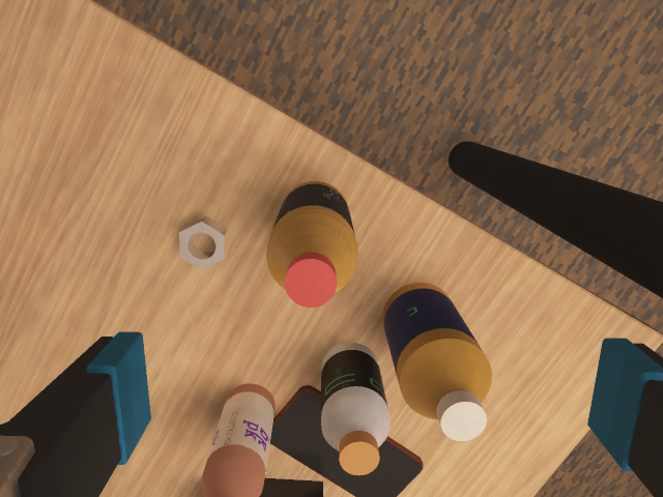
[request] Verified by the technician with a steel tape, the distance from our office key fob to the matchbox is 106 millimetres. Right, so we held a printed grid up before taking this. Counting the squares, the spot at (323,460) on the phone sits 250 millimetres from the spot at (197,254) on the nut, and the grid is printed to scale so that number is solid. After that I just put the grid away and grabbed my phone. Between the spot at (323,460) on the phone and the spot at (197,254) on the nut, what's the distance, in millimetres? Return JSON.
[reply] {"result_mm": 250}
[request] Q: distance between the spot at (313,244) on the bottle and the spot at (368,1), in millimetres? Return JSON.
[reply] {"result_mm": 1040}
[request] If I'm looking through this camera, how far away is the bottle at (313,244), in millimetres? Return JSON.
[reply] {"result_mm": 312}
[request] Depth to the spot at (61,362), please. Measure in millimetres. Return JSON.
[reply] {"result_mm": 497}
